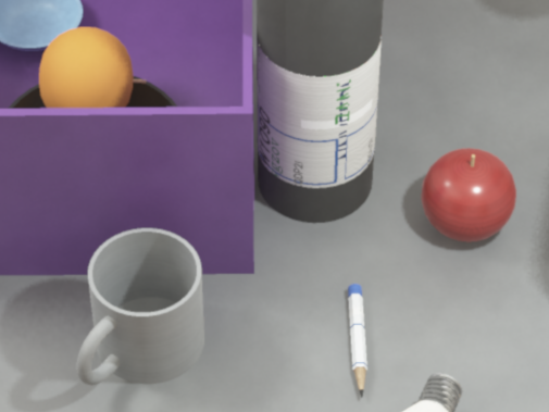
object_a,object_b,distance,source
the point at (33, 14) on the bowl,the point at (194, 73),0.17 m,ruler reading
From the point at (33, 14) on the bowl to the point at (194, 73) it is 0.17 m.
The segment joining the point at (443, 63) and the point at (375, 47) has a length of 0.26 m.
